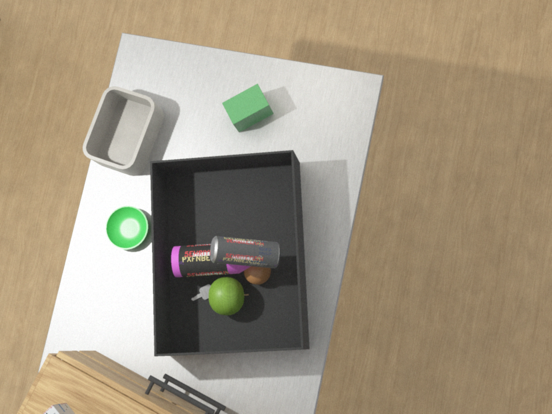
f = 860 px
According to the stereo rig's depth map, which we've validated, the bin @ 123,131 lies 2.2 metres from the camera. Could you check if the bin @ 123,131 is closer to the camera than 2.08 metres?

No.

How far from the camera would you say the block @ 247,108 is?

The depth is 2.08 metres.

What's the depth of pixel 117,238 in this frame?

2.15 metres from the camera.

